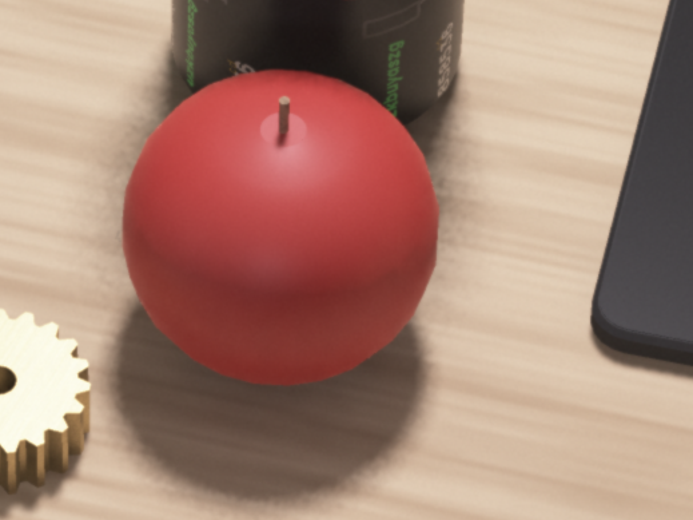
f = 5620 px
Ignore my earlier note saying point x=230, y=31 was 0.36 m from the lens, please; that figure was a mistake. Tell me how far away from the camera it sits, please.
Maybe 1.37 m.
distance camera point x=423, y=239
1.32 m from the camera.
